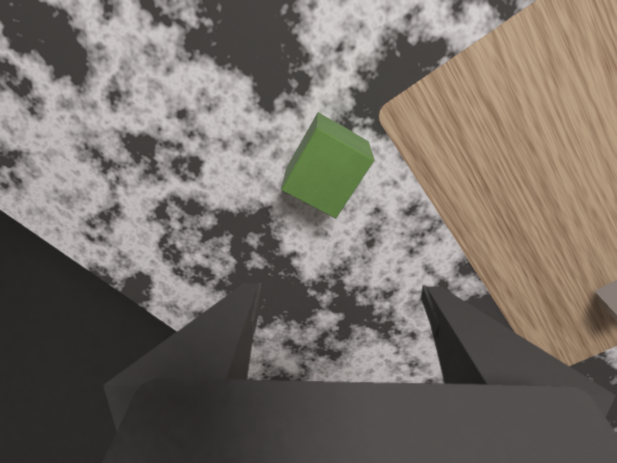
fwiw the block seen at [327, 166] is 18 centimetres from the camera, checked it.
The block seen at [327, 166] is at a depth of 18 centimetres.
